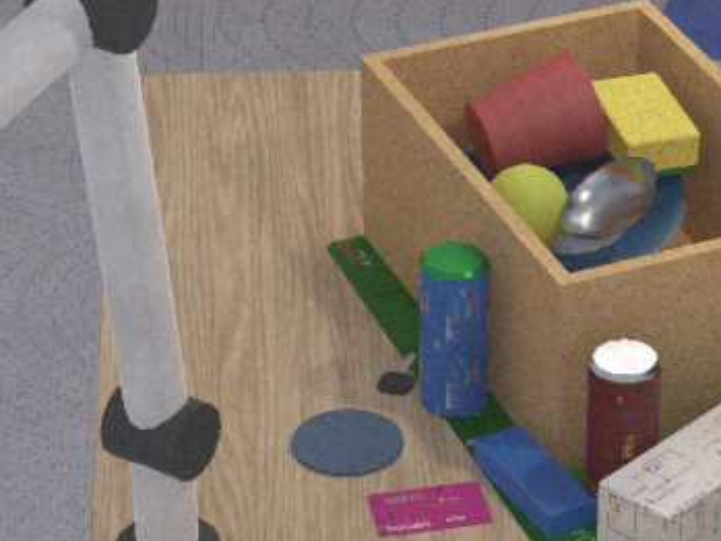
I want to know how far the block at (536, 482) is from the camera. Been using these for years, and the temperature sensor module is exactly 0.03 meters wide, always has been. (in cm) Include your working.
Actual size ≈ 4.5 cm
Edge pixels: (515, 501), (556, 460)
Size in the image = sqrt((556 - 515)^2 + (501 - 460)^2) = 58 px
Focal length ≈ 3300 px
Depth = focal length * actual size / size in the image = 3300 * 4.5 / 58 = 256.0 cm
